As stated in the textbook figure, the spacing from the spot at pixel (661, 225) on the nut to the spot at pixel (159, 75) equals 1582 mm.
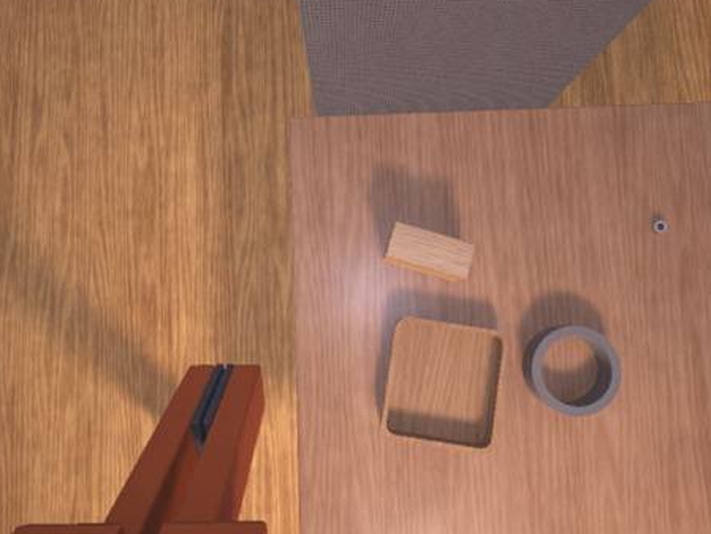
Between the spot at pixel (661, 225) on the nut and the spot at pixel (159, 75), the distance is 1582 mm.
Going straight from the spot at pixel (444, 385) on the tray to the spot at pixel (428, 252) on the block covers 190 mm.
